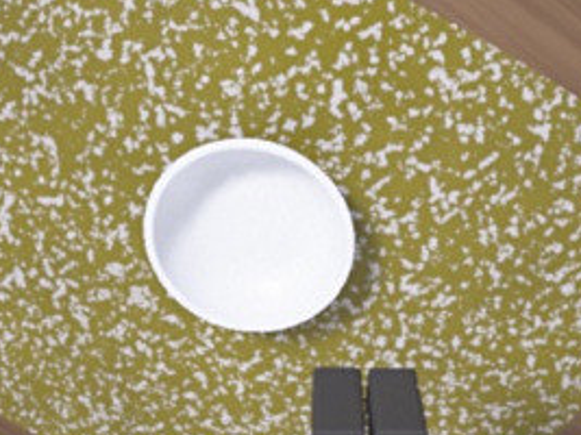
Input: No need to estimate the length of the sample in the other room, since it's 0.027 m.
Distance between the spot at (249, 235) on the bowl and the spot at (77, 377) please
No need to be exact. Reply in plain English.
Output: About 0.13 m apart.
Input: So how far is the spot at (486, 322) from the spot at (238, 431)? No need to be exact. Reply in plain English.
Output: My estimate is 0.14 m.
